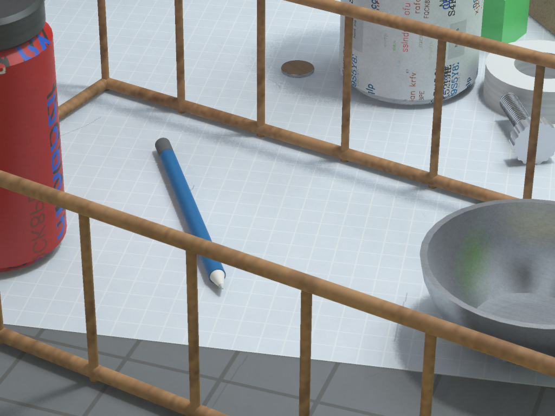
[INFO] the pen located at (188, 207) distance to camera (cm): 76.6
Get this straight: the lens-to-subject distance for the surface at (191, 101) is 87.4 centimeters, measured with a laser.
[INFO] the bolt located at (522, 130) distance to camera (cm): 80.6
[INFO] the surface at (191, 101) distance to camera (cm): 87.4
